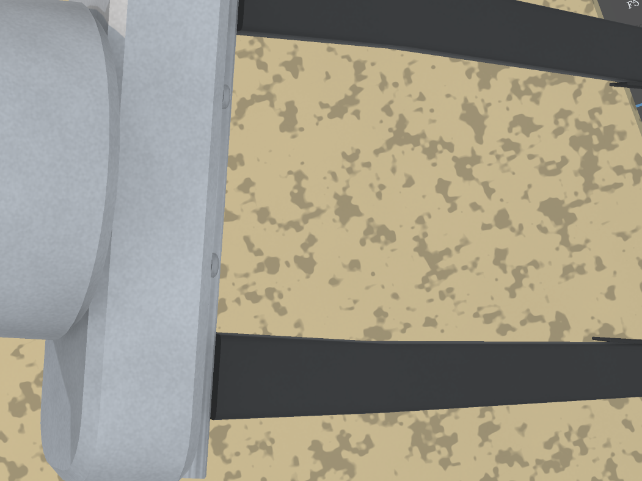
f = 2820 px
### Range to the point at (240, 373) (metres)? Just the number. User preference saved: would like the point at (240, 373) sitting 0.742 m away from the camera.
0.577

